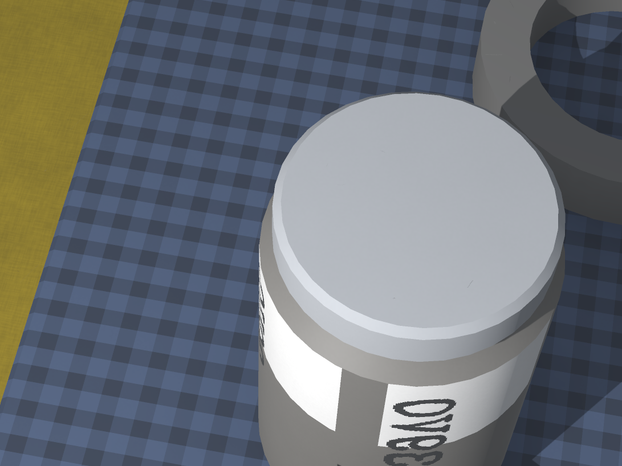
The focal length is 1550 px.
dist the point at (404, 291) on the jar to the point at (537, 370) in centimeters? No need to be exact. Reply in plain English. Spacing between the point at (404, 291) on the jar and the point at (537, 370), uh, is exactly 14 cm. Straight line: 14 cm.
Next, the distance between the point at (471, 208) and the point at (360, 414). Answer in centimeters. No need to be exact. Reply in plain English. 6 cm
